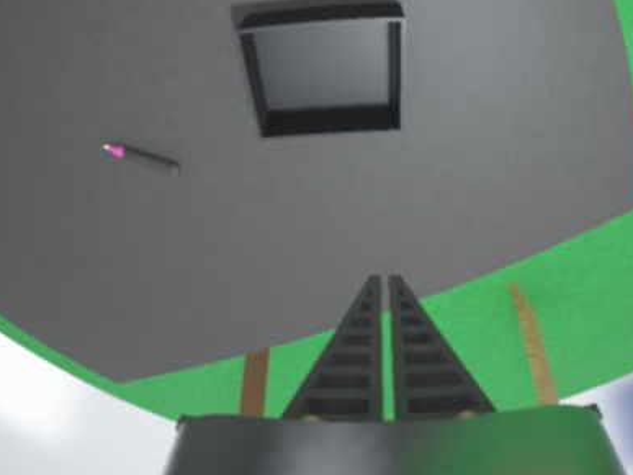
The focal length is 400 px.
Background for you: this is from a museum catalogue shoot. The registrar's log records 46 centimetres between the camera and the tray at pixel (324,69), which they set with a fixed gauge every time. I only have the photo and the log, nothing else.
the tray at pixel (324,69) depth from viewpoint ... 46 centimetres
